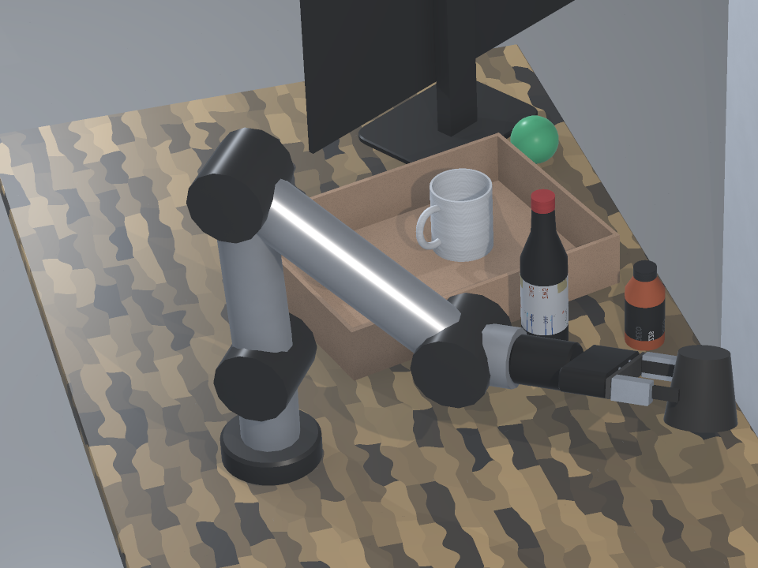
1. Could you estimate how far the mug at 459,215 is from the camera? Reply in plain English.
4.37 m or so.
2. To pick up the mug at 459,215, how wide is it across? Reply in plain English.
Maybe 0.1 m.
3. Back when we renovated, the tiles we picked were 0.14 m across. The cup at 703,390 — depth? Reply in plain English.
The depth is 3.78 m.
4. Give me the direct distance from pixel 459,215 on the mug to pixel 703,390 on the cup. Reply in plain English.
Close to 0.69 m.
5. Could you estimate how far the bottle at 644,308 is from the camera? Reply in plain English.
It's 4.2 m away.
